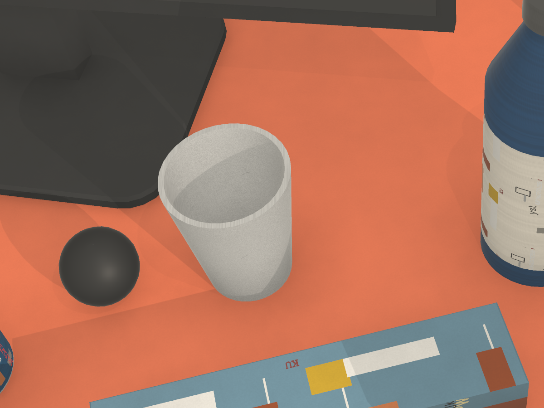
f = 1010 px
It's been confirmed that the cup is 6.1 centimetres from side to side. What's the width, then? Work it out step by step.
Physical size ≈ 6.1 cm (given)
No estimate is needed, so the answer is 6.1 cm.
